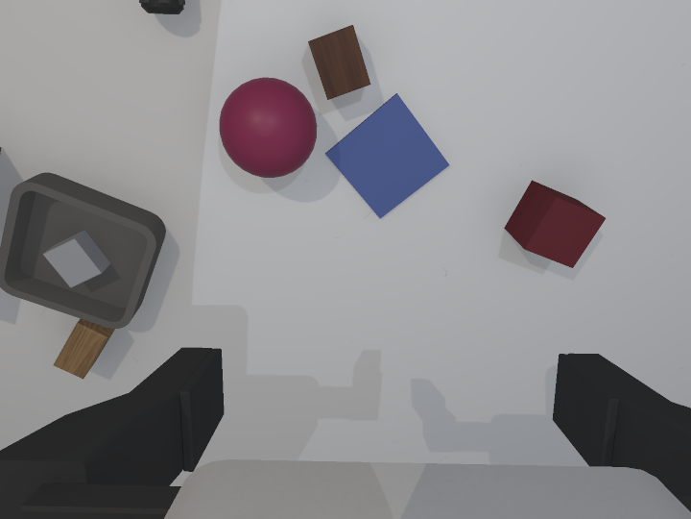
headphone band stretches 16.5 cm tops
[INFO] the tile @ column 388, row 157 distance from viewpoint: 31.9 cm
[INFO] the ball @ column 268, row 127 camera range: 25.5 cm
